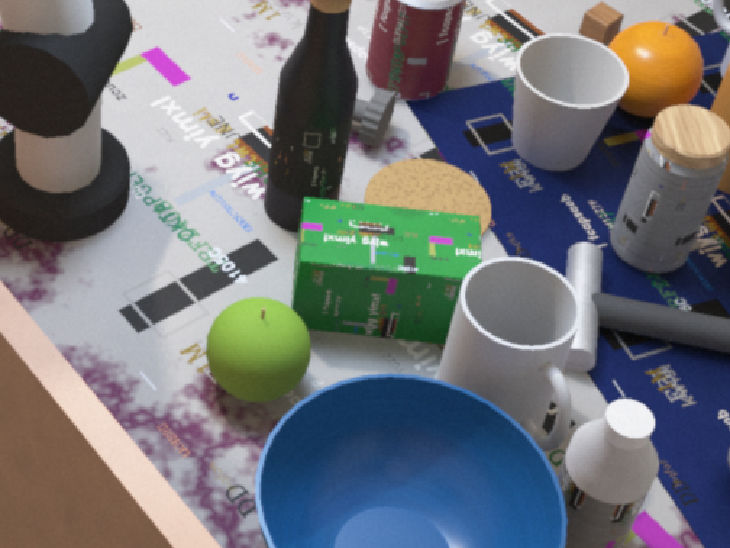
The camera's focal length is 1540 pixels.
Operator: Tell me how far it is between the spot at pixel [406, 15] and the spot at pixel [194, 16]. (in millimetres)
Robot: 223
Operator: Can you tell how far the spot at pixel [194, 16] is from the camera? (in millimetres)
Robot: 1404
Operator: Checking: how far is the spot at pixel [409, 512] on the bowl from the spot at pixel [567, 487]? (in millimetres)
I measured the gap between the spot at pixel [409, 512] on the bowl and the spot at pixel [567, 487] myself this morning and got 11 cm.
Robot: 110
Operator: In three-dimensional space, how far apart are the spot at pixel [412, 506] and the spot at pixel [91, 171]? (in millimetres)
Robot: 352
